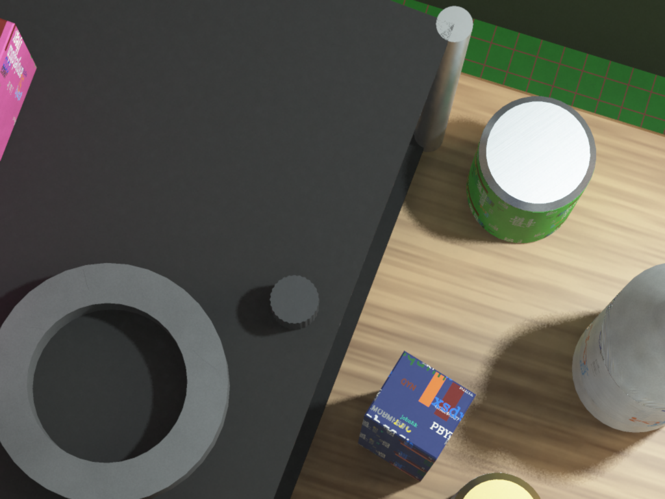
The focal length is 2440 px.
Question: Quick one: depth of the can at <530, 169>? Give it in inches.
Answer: about 53.7 inches

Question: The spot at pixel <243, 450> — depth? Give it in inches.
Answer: about 46.3 inches

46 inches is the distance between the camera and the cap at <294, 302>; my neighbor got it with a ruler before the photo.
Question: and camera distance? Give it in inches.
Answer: 46 inches

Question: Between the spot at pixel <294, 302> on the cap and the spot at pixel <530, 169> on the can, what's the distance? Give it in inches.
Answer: about 9.8 inches

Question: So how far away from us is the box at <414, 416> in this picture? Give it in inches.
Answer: about 50 inches

